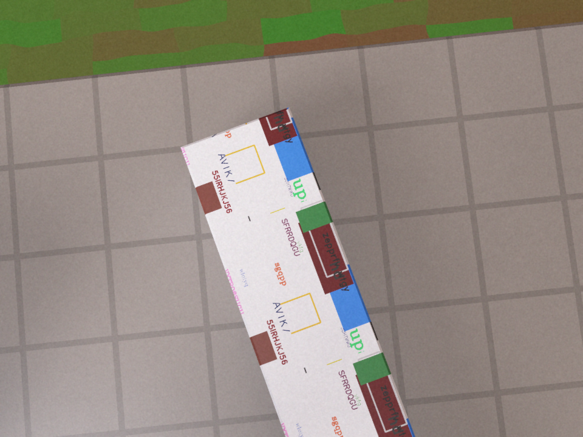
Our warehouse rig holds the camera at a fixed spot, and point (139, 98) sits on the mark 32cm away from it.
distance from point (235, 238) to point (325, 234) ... 2.6cm
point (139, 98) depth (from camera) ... 32cm
